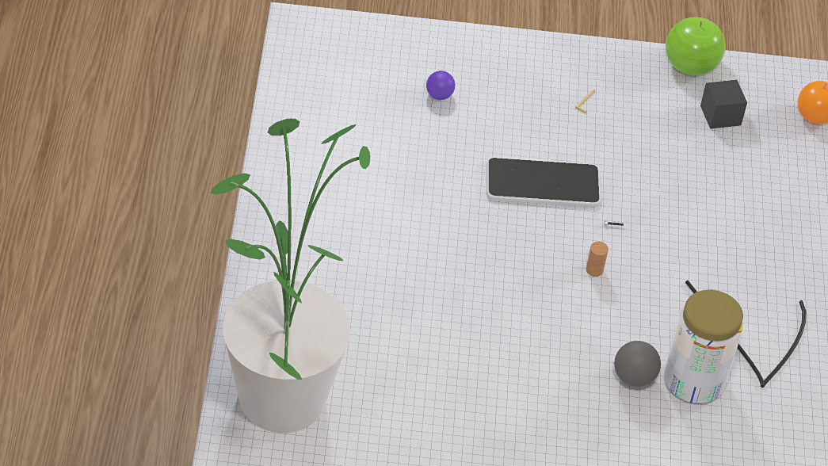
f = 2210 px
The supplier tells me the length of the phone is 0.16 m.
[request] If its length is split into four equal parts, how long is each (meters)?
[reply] 0.04
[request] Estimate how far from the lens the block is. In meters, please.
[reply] 3.18
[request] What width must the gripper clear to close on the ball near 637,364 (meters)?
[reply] 0.06
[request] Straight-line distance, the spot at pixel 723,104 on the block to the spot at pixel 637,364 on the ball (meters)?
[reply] 0.52
